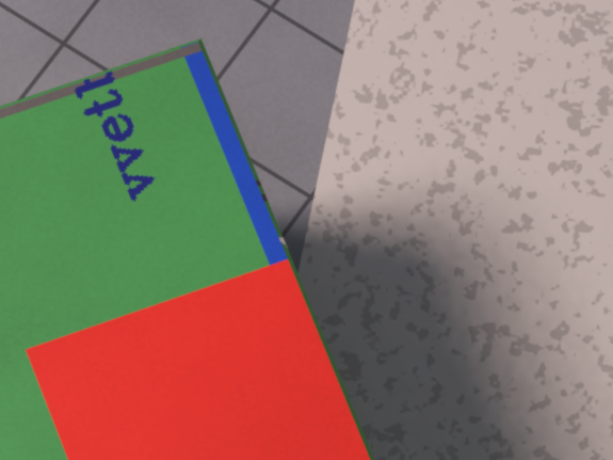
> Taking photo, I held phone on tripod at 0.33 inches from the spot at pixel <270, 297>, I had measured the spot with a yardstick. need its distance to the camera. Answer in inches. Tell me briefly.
About 34.5 inches, going by the photo. Is 0.33 inches a typo?
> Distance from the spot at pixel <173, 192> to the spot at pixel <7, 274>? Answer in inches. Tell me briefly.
Just about 1.2 inches.
